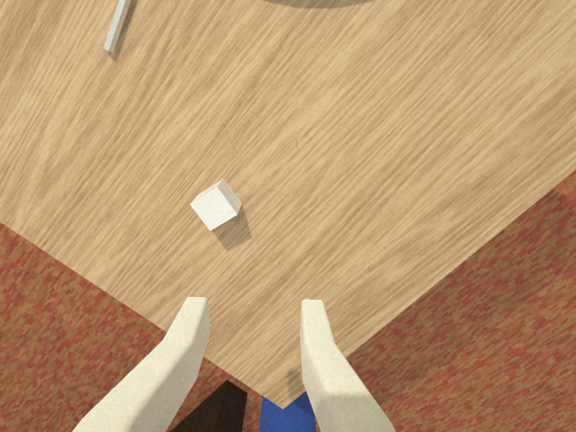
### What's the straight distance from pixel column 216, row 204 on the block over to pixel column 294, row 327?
13.2 cm

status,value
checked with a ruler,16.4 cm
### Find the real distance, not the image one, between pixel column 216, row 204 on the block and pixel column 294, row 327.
16.4 cm

